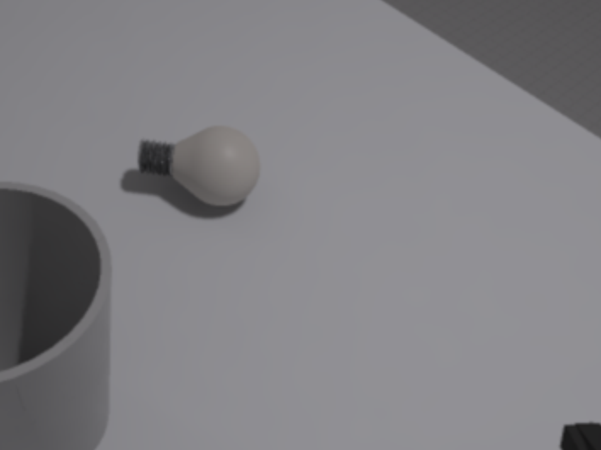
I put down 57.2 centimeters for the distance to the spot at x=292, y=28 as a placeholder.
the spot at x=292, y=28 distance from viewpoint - 46 centimeters
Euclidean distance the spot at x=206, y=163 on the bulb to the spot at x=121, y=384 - 10.8 centimeters
